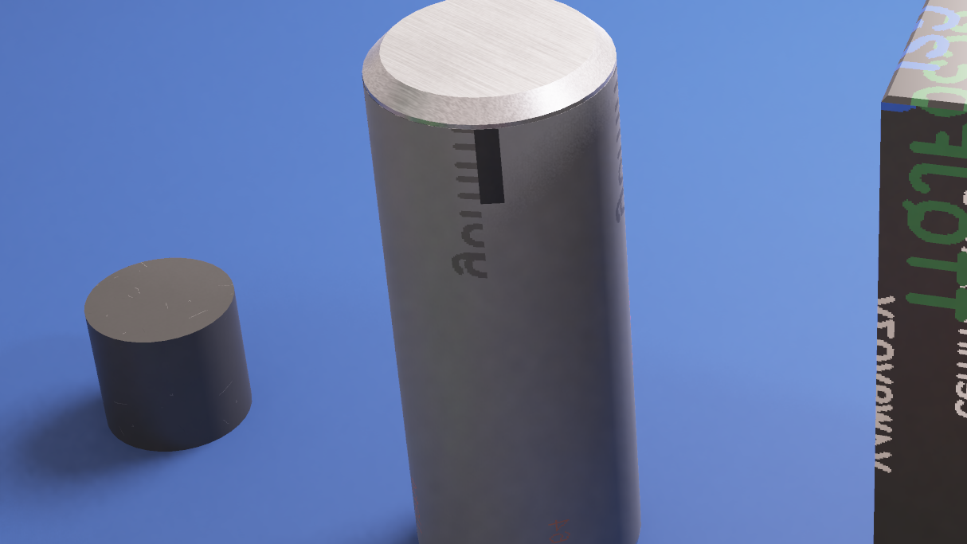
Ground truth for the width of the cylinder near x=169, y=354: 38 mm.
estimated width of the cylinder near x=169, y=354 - 38 mm.
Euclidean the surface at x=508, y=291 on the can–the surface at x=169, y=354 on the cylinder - 131 mm.
